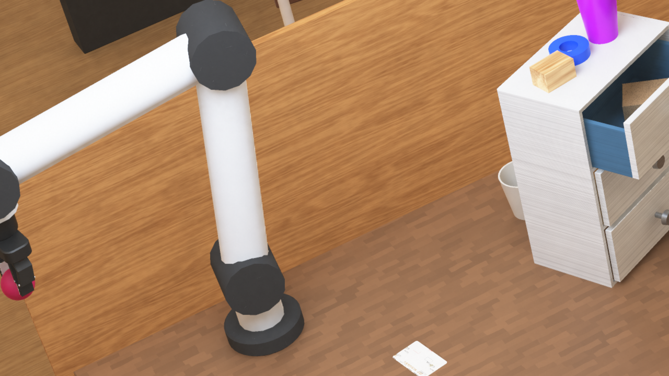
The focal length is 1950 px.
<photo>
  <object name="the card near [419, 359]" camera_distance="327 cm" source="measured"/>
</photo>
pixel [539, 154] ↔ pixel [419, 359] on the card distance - 40 cm
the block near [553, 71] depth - 315 cm
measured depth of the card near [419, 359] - 327 cm
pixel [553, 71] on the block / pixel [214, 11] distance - 56 cm
